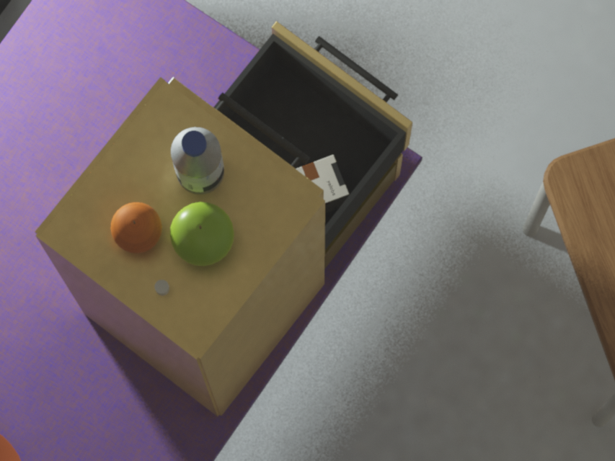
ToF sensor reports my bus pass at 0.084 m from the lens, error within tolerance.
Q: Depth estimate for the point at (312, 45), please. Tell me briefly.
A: 4.4 m.
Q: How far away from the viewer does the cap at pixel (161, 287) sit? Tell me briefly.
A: Roughly 2.88 m.
